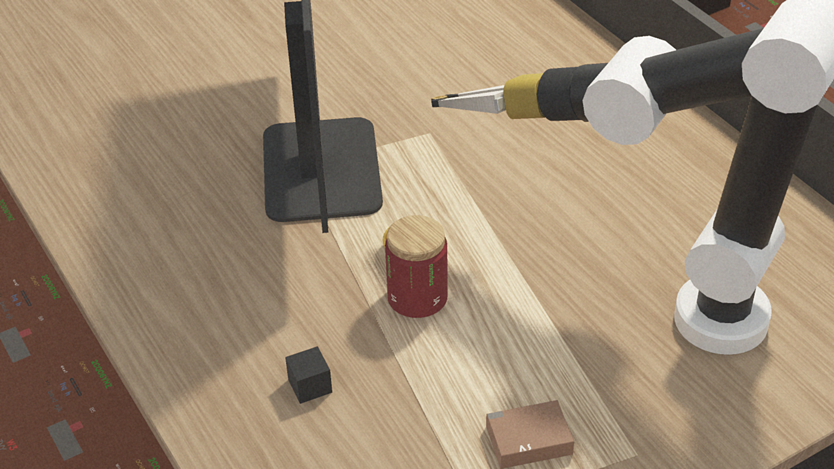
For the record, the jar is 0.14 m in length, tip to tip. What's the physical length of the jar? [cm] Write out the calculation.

Real size = 14.0 cm, as given
No estimate is needed, so the answer is 14.0 cm.
